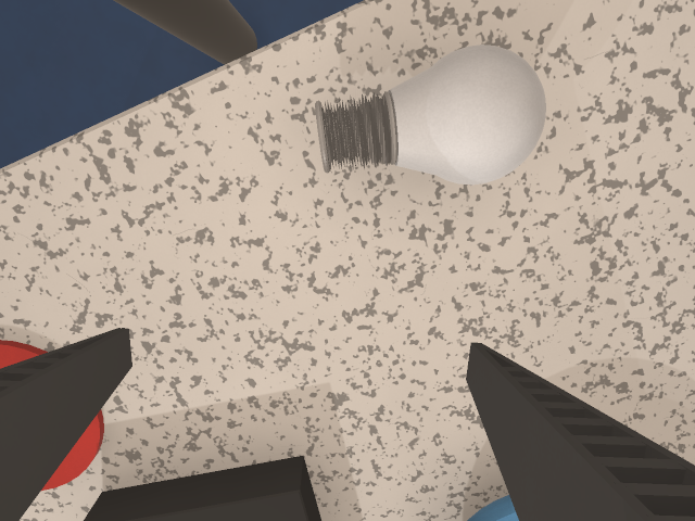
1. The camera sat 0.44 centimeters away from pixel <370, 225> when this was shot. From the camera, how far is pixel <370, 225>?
About 18.4 centimeters, going by the photo. Is 0.44 centimeters a typo?
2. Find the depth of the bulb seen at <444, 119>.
13.2 centimeters
